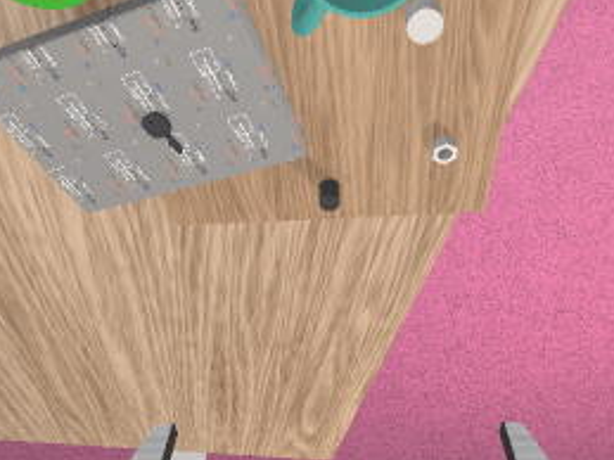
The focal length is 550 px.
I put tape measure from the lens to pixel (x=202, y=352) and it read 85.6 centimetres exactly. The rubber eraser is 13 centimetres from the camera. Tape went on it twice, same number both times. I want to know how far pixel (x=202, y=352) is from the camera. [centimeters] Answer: 85.6 centimetres
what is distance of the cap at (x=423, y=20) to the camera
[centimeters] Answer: 42.8 centimetres
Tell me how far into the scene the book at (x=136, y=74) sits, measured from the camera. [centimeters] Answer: 47 centimetres
